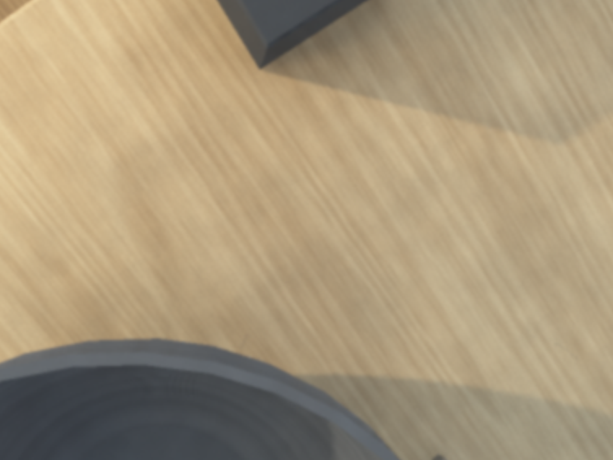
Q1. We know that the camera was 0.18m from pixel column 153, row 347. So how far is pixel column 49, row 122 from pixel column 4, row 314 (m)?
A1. 0.09

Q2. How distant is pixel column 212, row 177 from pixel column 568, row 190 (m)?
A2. 0.17

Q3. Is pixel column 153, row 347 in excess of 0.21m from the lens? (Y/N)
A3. N

